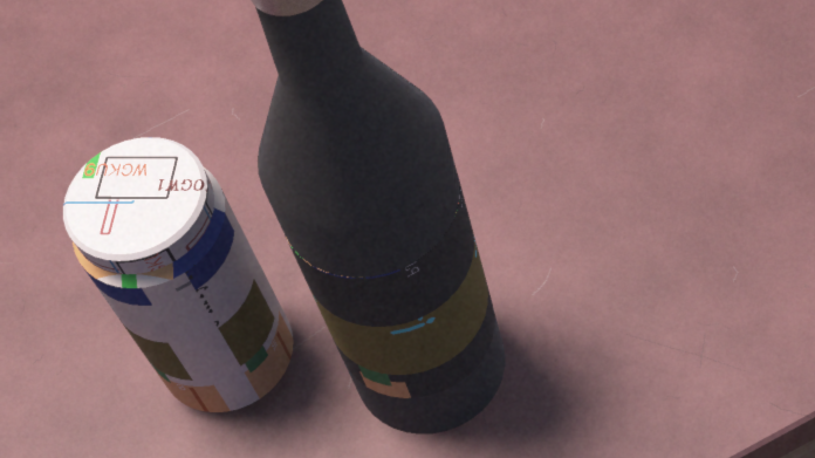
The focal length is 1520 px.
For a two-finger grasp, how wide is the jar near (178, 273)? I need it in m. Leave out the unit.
0.068

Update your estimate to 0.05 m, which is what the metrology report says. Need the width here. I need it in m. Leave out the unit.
0.05

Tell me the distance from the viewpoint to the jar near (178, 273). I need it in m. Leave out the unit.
0.481

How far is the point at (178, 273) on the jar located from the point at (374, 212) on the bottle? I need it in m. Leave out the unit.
0.086

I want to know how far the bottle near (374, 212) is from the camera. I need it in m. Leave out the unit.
0.428

